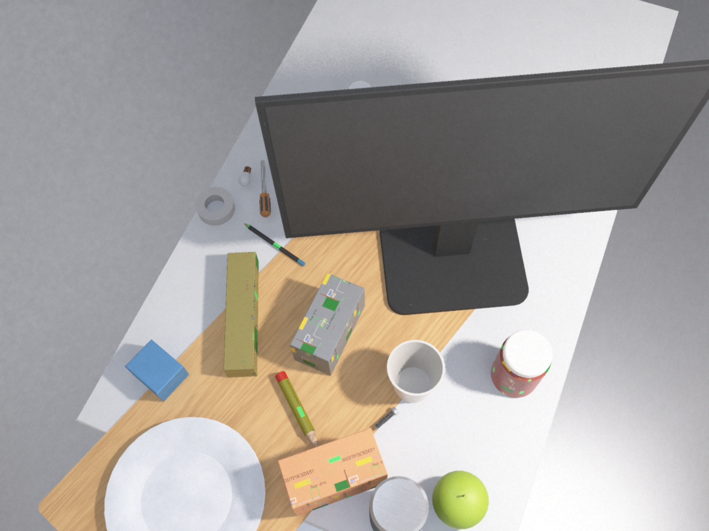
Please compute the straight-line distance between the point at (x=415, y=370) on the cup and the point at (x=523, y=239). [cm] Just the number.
28.4
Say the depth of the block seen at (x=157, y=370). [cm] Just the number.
107.3
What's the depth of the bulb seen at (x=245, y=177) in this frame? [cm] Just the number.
123.7
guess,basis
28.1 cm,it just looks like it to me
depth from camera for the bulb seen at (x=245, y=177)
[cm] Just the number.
123.7
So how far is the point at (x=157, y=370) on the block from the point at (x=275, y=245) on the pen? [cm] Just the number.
27.1
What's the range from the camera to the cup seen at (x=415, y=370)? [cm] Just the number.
110.6
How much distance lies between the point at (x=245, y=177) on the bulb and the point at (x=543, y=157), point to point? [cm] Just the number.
52.3
